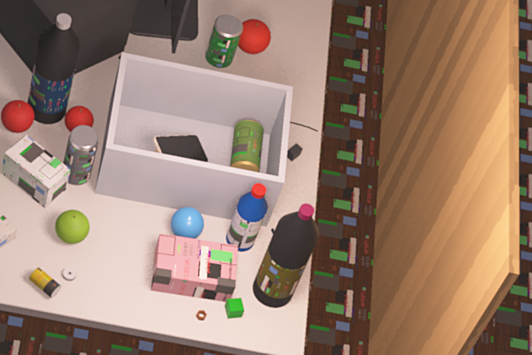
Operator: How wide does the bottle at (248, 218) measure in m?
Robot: 0.06 m
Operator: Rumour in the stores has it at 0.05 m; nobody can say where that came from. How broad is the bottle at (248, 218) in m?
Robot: 0.06 m
